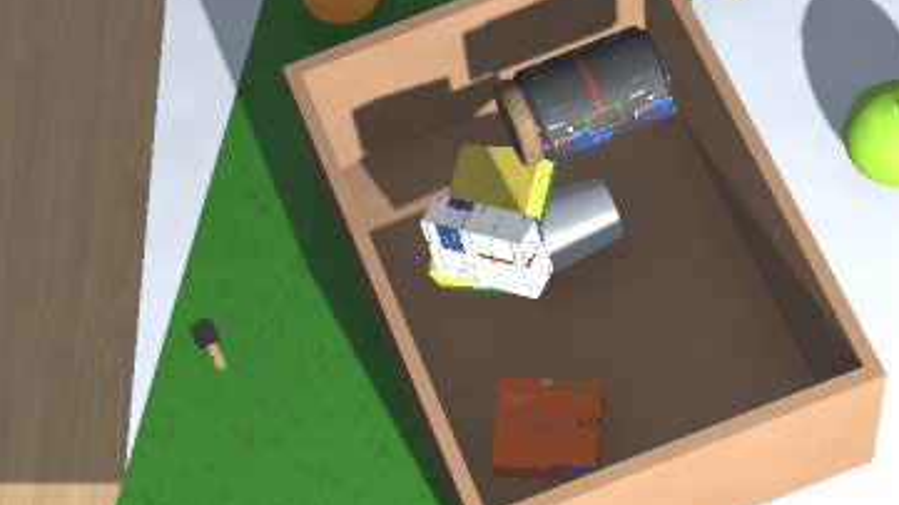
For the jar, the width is 0.07 m.
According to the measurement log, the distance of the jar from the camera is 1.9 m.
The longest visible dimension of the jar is 0.13 m.
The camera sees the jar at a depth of 1.9 m.
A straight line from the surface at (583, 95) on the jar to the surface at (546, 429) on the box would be 0.27 m long.
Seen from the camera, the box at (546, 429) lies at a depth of 1.94 m.
